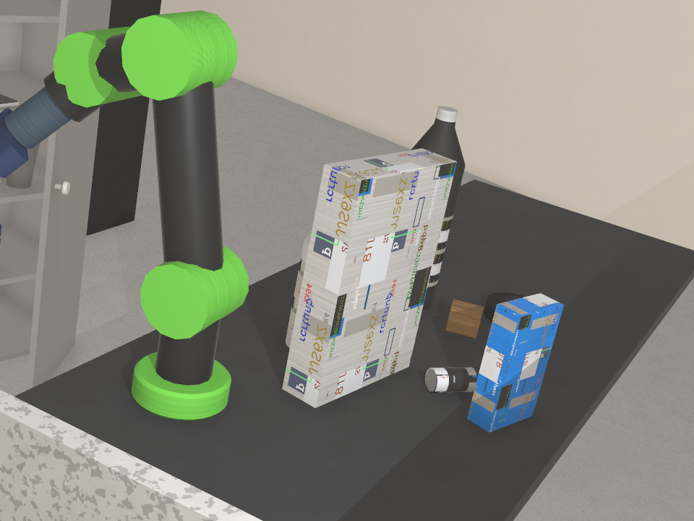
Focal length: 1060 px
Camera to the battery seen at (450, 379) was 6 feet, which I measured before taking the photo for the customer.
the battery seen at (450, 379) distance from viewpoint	6 feet
